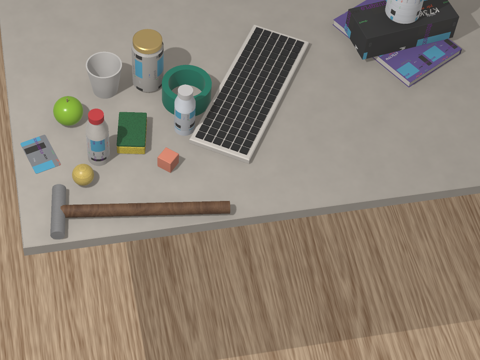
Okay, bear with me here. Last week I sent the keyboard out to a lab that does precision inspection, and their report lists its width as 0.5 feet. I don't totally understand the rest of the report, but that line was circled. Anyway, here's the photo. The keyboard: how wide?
0.5 feet
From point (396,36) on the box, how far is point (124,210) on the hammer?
~2.7 feet
